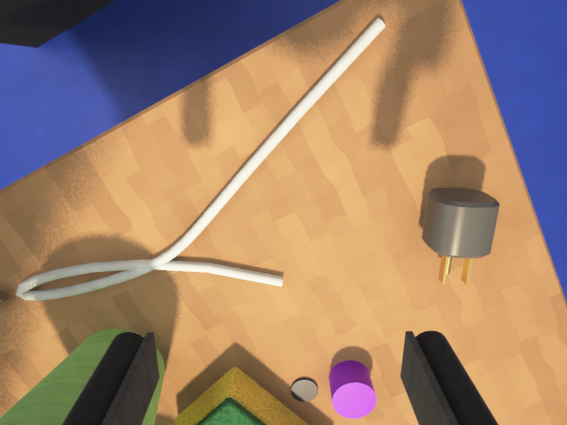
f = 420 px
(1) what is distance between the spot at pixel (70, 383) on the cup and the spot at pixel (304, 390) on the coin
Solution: 141 millimeters
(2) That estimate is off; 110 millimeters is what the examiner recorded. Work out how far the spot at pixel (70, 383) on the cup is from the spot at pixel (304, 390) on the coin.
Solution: 110 millimeters
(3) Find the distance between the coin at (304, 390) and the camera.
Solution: 213 millimeters
